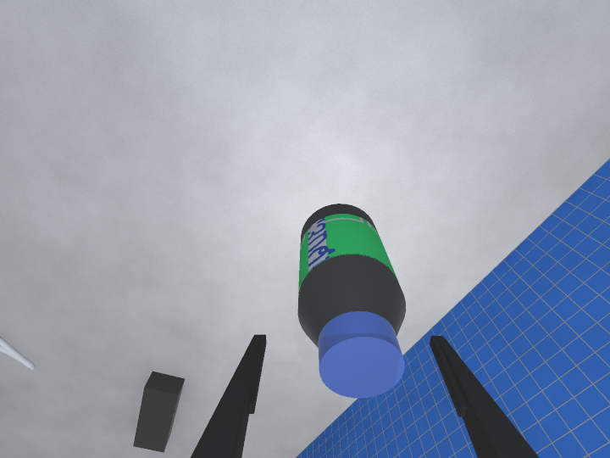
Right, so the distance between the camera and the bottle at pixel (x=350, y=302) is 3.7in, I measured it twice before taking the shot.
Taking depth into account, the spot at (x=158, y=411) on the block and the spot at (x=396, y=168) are 7.2in apart.
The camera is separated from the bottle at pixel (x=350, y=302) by 3.7in.
